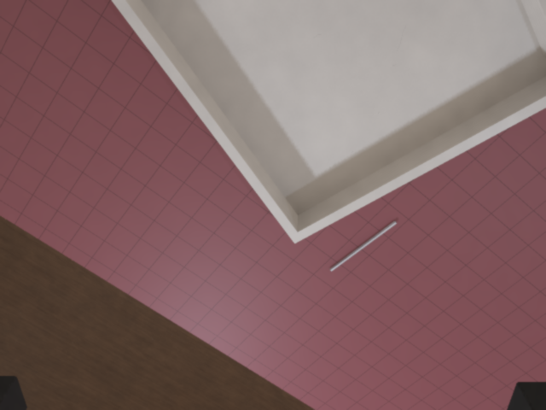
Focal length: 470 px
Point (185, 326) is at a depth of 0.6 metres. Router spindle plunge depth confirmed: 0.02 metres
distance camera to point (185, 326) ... 0.6 metres
